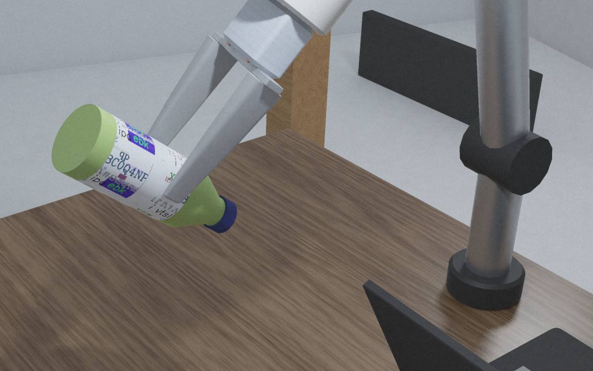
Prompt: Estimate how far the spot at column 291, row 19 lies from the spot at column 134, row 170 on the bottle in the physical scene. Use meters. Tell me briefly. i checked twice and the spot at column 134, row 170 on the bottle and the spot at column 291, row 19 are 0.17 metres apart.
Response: I get 0.17 metres.

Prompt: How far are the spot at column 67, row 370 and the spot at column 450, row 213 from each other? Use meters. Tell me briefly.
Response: 2.24 metres

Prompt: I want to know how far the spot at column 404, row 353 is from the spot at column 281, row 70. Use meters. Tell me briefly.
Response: Straight line: 0.28 metres.

